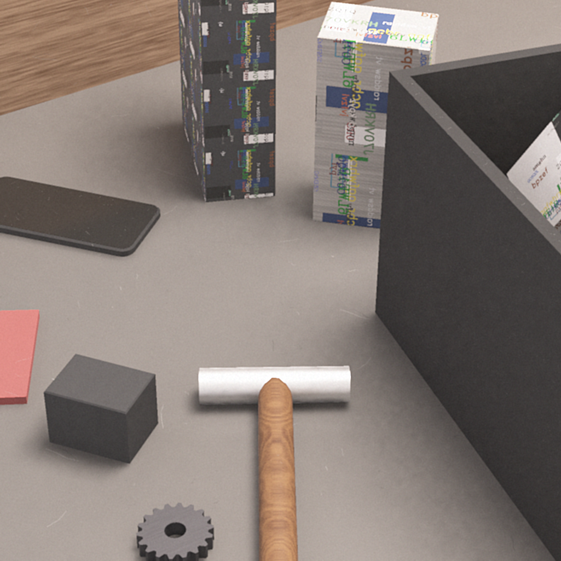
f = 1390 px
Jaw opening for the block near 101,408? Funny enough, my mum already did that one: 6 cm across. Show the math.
True size = 6.0 cm, as given
There's nothing to calculate: the width is 6.0 cm.
